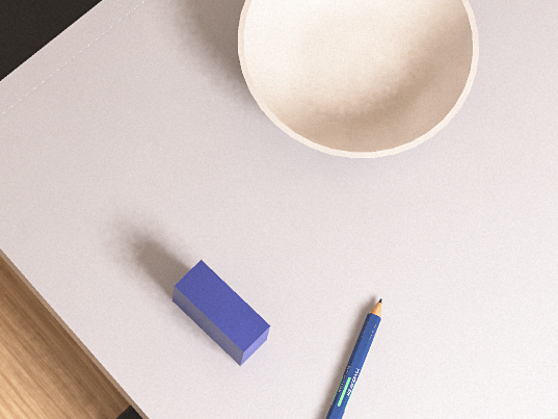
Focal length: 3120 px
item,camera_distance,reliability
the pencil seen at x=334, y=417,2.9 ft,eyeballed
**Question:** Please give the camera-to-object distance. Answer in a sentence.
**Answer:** The z-distance from the camera to the pencil seen at x=334, y=417 is 5 ft.

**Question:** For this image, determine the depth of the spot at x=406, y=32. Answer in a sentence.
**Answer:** In camera coordinates, the spot at x=406, y=32 has a depth of 5.2 ft.

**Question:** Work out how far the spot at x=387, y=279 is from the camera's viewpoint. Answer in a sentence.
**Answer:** The spot at x=387, y=279 is at a depth of 5.1 ft.

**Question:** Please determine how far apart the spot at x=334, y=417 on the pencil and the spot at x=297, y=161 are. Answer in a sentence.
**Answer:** The direct distance between the spot at x=334, y=417 on the pencil and the spot at x=297, y=161 works out to 0.4 ft.

